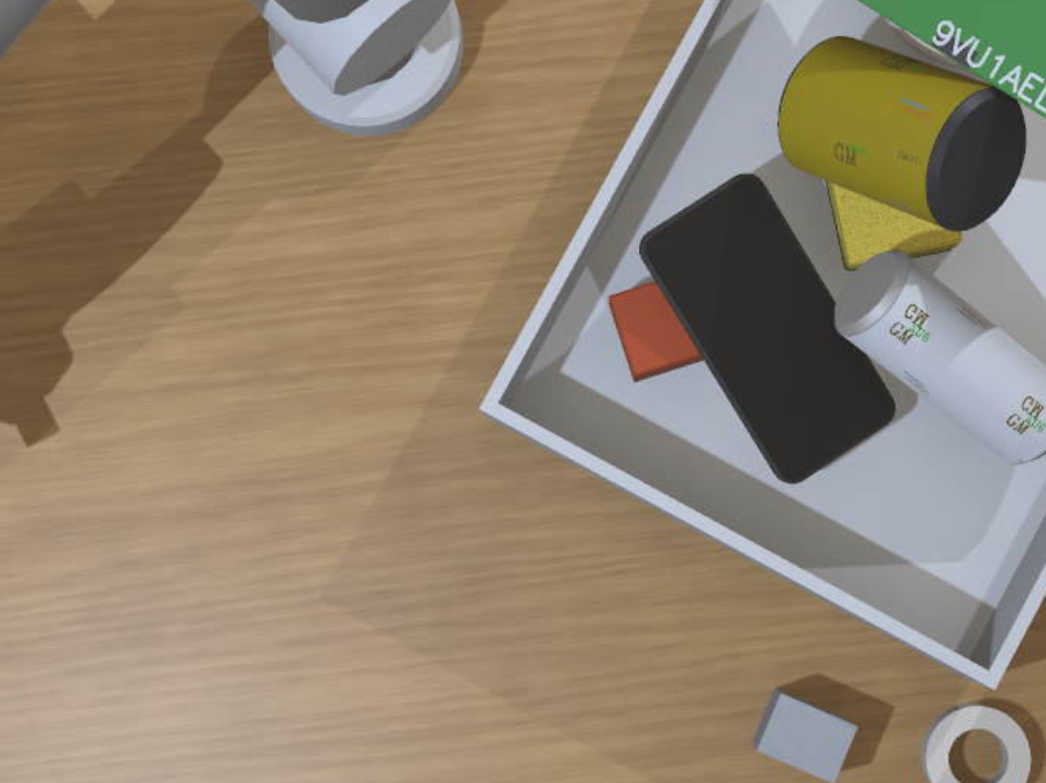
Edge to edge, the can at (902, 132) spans 7 centimetres.
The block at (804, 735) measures 3 centimetres across.
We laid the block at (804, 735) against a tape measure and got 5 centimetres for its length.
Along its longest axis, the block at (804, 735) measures 5 centimetres.
